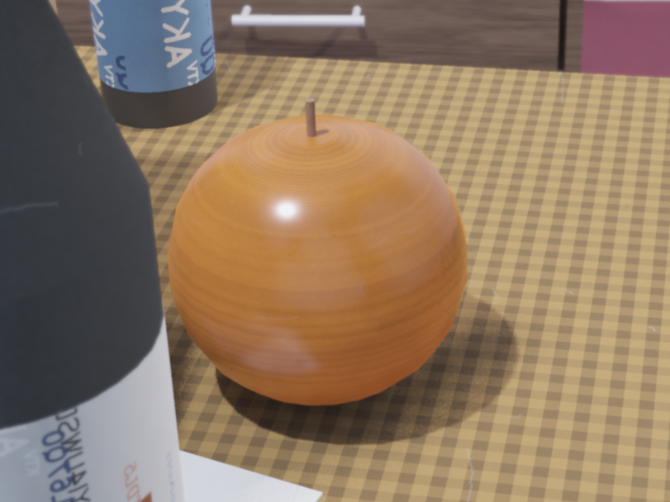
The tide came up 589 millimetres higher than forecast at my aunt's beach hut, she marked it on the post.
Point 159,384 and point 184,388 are 186 millimetres apart.
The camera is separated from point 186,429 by 442 millimetres.
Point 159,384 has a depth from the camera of 274 millimetres.
